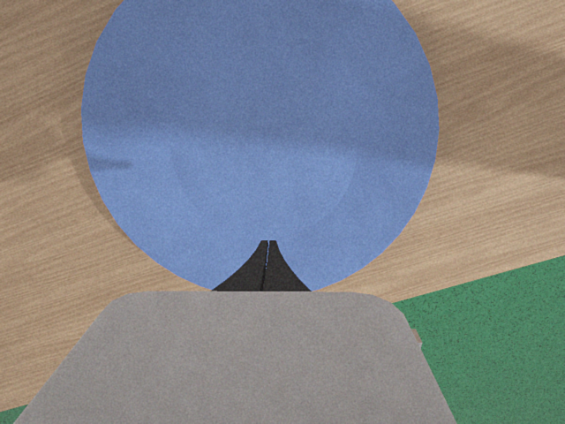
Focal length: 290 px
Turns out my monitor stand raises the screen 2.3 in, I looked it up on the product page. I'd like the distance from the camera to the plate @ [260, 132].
The z-distance from the camera to the plate @ [260, 132] is 9 in.
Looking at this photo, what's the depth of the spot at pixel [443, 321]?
The distance from the camera to the spot at pixel [443, 321] is 54.1 in.
